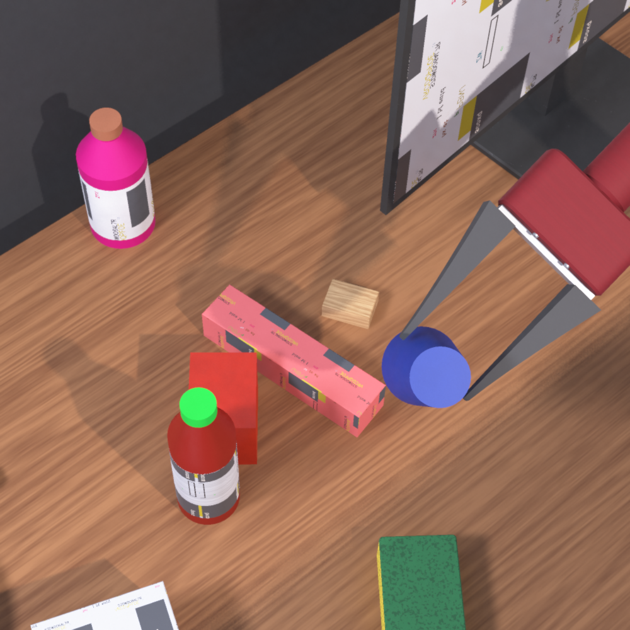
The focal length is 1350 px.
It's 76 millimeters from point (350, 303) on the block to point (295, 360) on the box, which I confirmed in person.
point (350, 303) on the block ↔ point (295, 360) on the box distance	76 millimeters
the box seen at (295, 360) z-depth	997 millimeters
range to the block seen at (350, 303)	1044 millimeters
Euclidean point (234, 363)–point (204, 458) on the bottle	107 millimeters
